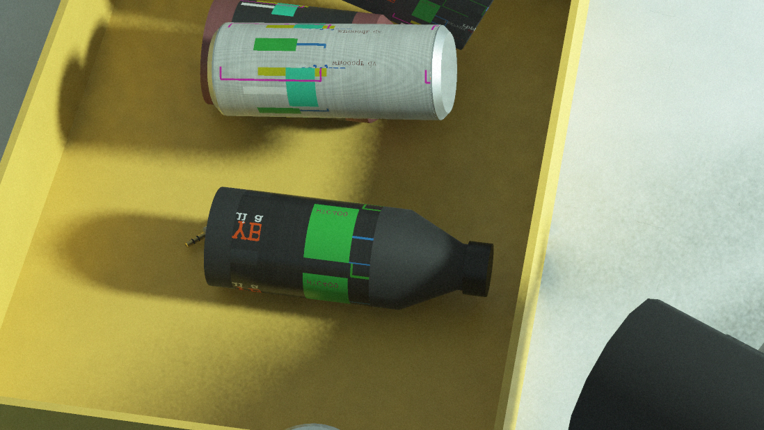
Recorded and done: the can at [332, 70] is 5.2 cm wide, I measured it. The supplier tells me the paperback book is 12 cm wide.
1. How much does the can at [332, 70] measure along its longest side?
13.9 cm
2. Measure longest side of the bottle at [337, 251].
15.7 cm
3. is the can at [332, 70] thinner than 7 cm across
Yes
